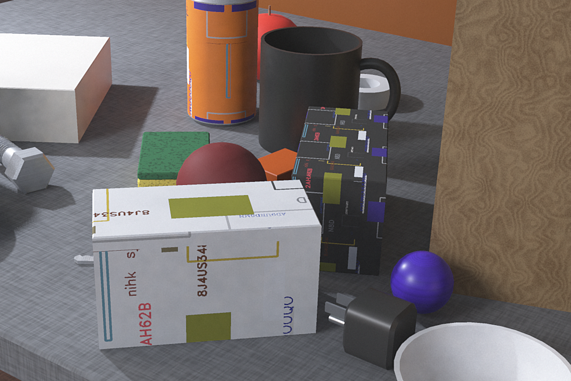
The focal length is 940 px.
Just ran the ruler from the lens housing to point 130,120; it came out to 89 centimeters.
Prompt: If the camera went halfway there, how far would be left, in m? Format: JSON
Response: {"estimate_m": 0.445}

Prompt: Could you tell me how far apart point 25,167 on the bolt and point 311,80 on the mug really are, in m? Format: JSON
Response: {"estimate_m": 0.242}

